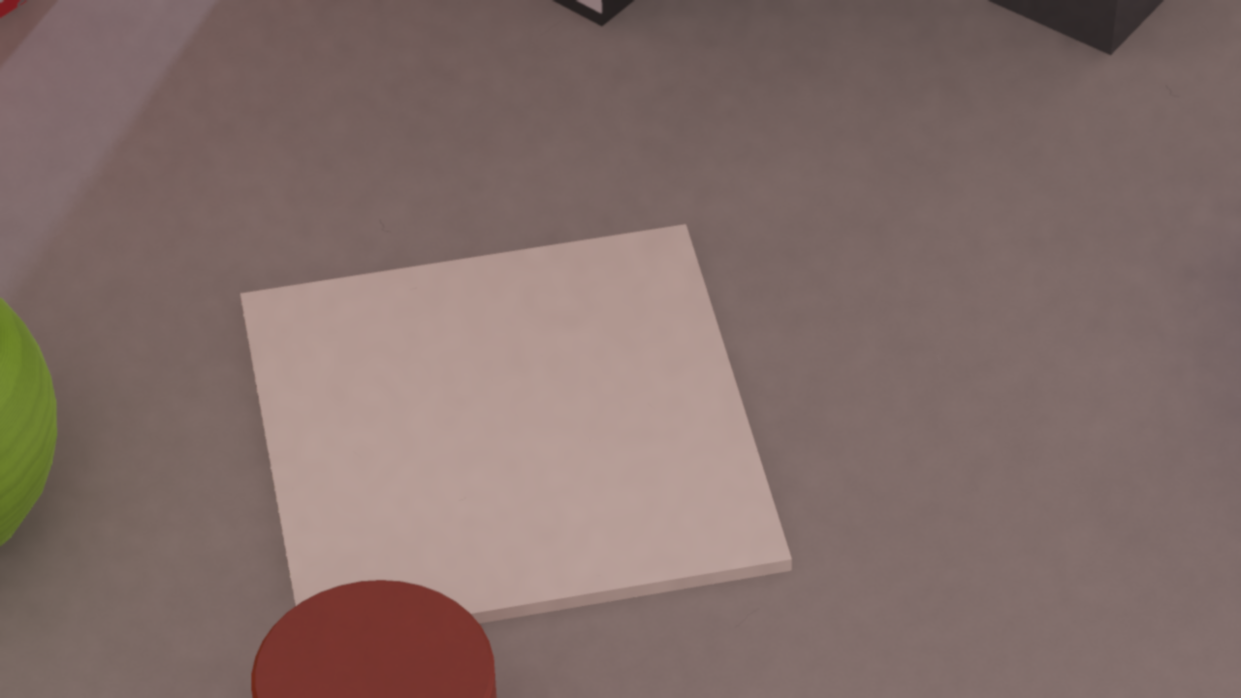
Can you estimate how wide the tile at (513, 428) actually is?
approximately 10.6 cm
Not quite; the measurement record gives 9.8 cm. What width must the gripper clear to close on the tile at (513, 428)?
9.8 cm
